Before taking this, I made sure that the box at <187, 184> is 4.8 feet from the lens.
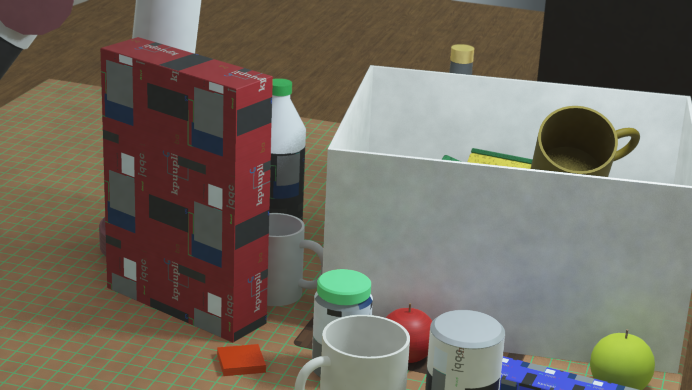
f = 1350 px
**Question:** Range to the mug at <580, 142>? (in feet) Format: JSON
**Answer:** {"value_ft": 5.1}

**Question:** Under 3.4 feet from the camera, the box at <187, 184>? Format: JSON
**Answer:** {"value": false}

